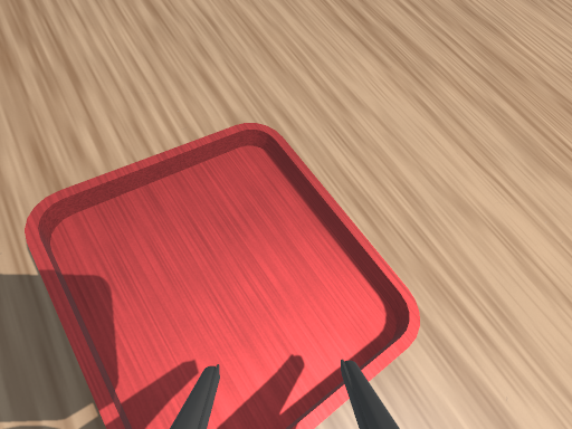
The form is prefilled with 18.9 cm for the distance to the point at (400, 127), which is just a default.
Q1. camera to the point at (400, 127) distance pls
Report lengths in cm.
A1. 23.2 cm

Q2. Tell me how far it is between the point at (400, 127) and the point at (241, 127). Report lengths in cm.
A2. 10.5 cm

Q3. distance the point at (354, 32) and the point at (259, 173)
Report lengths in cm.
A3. 15.8 cm

